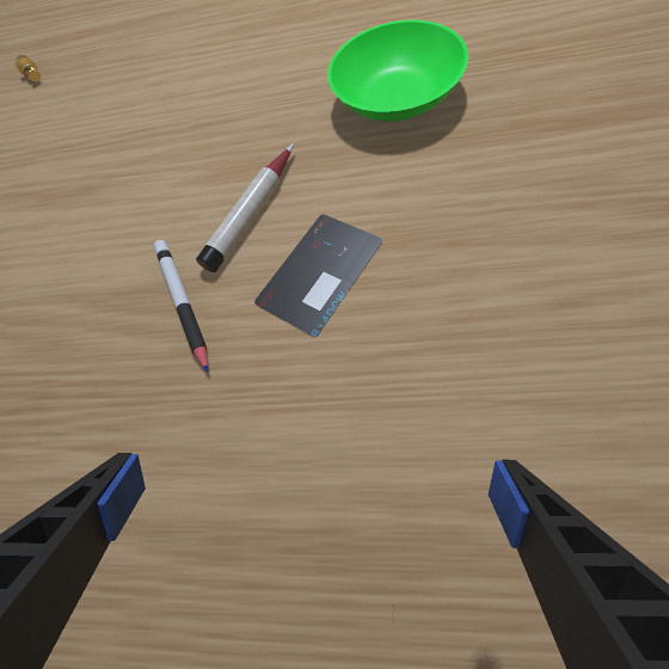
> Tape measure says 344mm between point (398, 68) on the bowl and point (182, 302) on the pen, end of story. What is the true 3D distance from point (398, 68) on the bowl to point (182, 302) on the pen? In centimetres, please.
In the real scene, point (398, 68) on the bowl and point (182, 302) on the pen are separated by 34.4 centimetres, point to point.
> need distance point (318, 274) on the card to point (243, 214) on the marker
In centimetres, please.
As the crow flies, point (318, 274) on the card to point (243, 214) on the marker is 9.5 centimetres.
